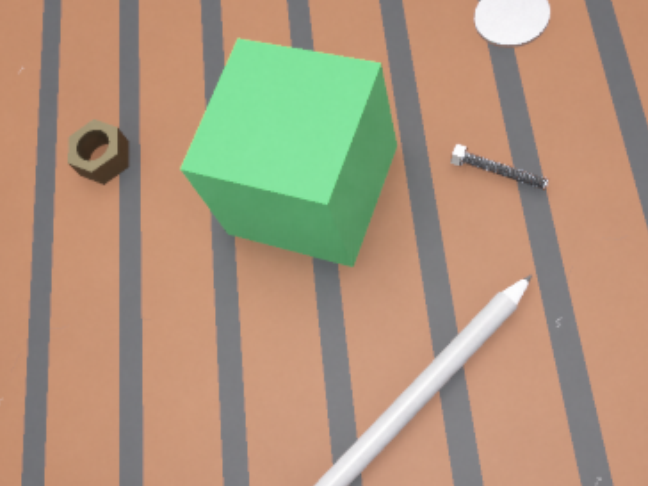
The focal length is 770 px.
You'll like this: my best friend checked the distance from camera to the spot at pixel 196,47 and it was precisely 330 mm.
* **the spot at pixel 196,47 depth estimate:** 330 mm
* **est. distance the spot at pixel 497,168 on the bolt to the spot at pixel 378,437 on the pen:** 104 mm
